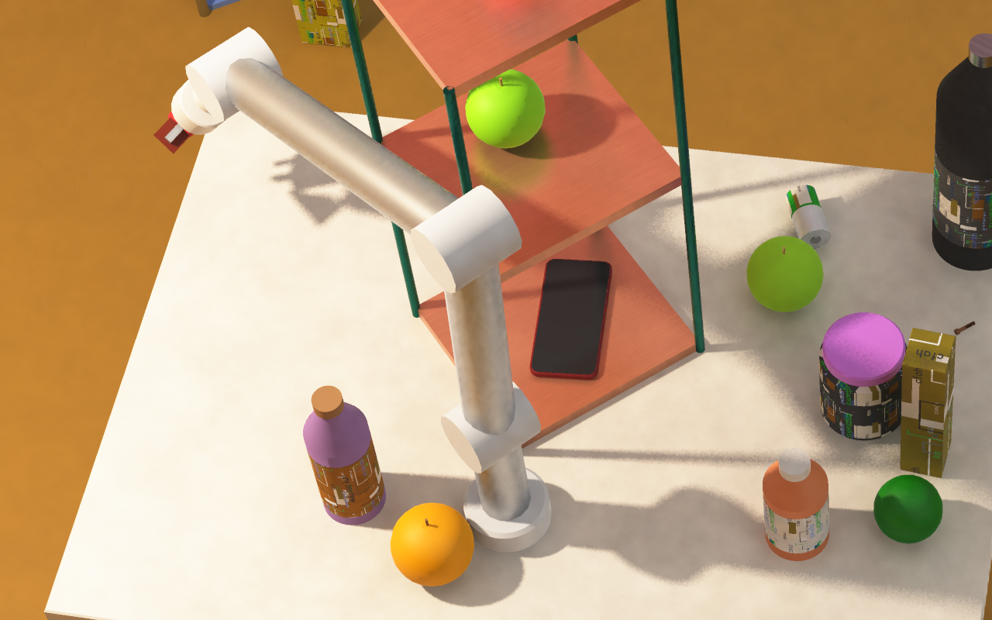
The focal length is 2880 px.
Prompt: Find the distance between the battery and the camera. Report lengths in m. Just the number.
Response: 3

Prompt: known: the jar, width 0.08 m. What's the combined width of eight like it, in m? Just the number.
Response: 0.64

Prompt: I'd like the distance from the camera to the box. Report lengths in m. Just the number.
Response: 2.75

